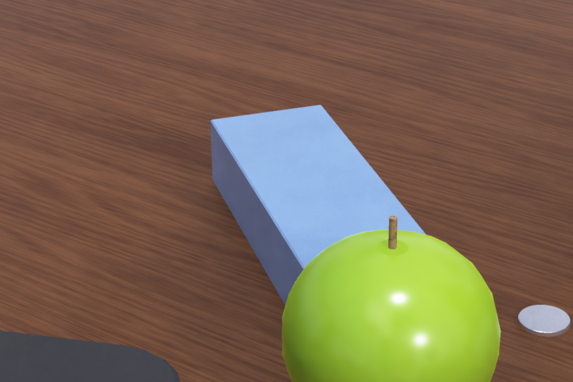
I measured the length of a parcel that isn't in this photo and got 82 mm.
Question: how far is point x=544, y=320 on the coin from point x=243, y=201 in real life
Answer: 127 mm

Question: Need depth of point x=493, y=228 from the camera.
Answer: 565 mm

